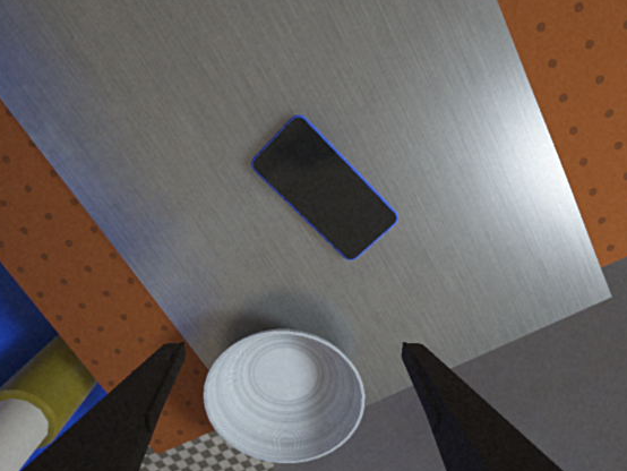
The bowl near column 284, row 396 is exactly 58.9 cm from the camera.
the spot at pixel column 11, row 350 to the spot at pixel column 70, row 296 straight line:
28.7 cm
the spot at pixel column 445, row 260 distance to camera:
52.5 cm
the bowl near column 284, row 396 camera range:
58.9 cm
